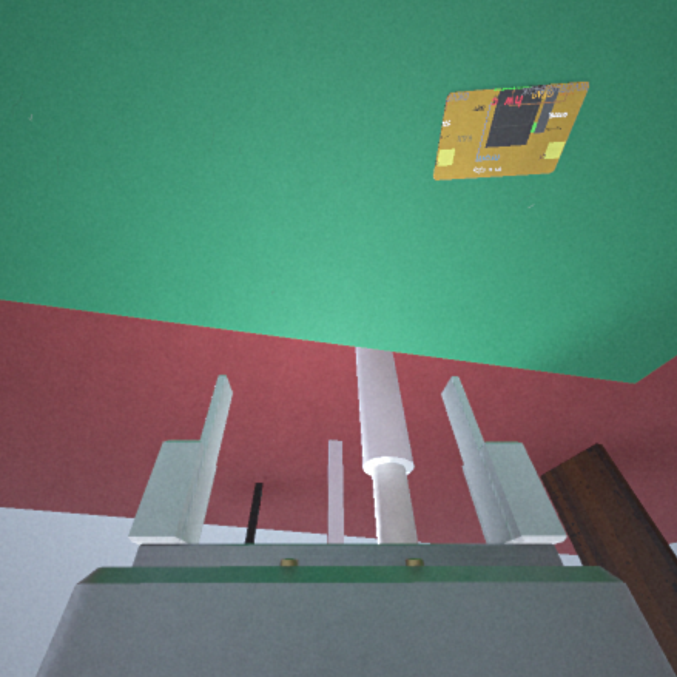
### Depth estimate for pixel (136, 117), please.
roughly 18 cm

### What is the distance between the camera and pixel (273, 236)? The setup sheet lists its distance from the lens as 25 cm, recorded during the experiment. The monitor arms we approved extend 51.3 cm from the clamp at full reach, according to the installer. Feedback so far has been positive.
25 cm

